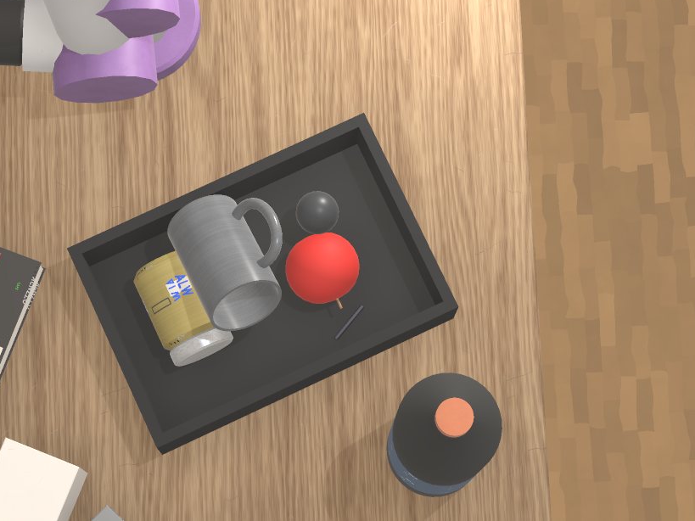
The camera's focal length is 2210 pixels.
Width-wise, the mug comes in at 0.09 m.
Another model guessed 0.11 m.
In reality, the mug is 0.09 m wide.
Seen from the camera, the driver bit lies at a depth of 2.07 m.
